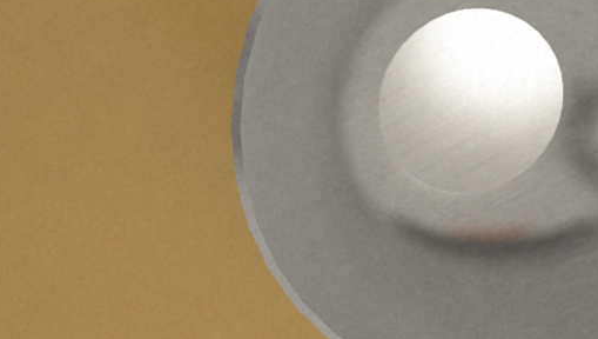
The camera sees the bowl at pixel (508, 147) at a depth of 0.295 metres.
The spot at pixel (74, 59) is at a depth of 0.288 metres.
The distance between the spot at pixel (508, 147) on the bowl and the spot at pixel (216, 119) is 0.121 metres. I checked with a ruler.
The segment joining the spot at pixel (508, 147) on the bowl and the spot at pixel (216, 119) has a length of 0.121 metres.
